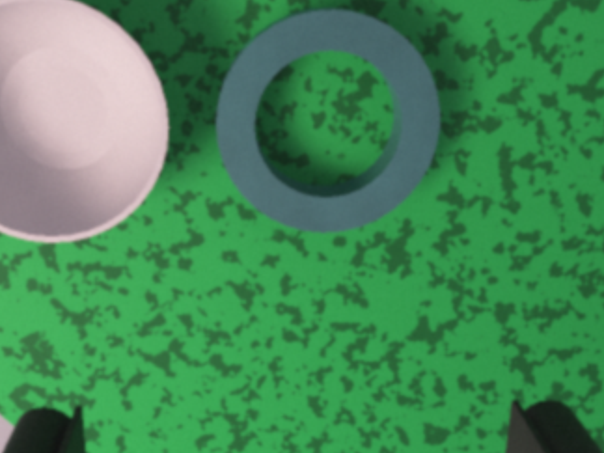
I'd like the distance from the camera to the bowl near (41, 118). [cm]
I'd say 41.1 cm.

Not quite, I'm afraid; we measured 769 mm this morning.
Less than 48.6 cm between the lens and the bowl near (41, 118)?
No.

